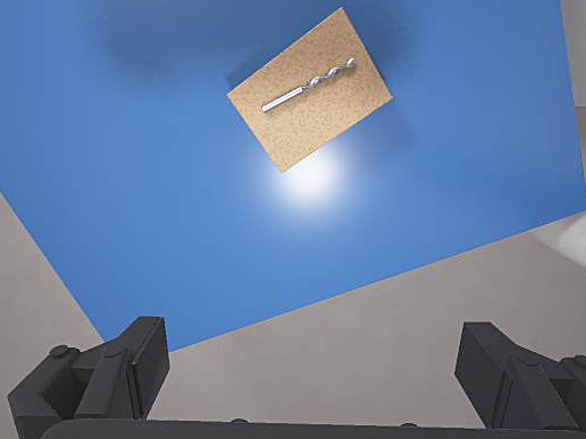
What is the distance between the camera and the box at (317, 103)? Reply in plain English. The camera is 32.2 centimeters from the box at (317, 103).
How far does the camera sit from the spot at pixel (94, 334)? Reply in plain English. Close to 130.8 centimeters.
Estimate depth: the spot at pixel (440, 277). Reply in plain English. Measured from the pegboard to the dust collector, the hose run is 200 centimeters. Somewhere near 123.7 centimeters.
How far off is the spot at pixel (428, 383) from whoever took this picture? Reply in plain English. About 138.7 centimeters.
